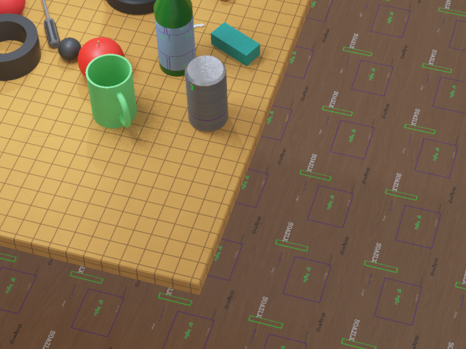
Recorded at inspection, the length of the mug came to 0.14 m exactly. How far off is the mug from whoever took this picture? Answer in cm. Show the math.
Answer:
Physical size = 14.0 cm, as given
Opposite edges: (106, 54), (115, 127)
Size in pixels = sqrt((115 - 106)^2 + (127 - 54)^2) = 74 px
Focal length ≈ 1350 px
Distance from the camera = focal length * physical size / size in pixels = 1350 * 14.0 / 74 = 255.4 cm
